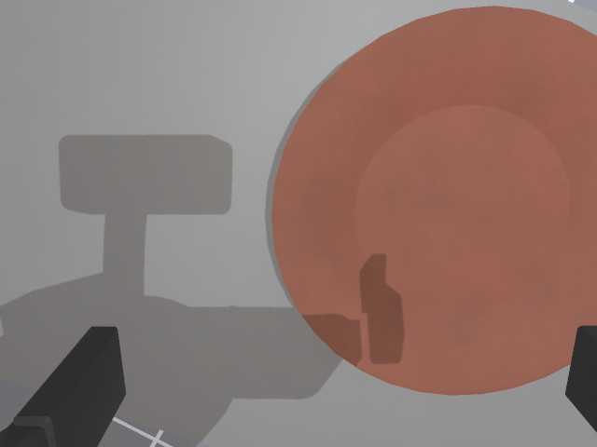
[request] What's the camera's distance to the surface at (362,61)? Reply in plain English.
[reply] The surface at (362,61) is at a depth of 20.1 centimetres.
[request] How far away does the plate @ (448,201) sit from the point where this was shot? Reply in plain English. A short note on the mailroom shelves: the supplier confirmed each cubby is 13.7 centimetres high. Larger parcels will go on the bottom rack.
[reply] The plate @ (448,201) sits 22.9 centimetres from the camera.
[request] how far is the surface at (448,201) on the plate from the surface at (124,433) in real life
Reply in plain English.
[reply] In the real scene, the surface at (448,201) on the plate and the surface at (124,433) are separated by 22.4 centimetres, point to point.
